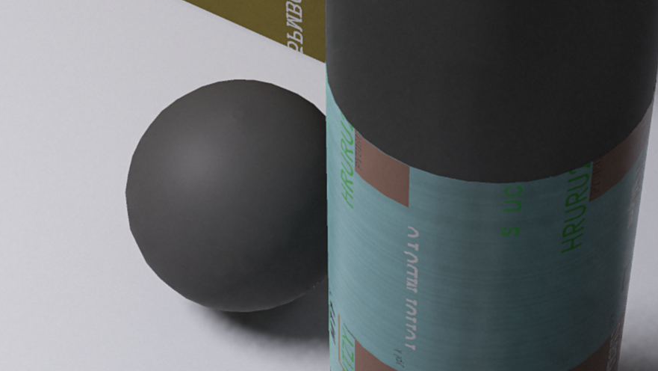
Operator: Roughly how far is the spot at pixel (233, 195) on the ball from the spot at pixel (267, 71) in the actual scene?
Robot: about 0.122m
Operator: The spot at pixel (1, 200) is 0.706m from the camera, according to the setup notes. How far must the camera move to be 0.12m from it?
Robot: 0.586m
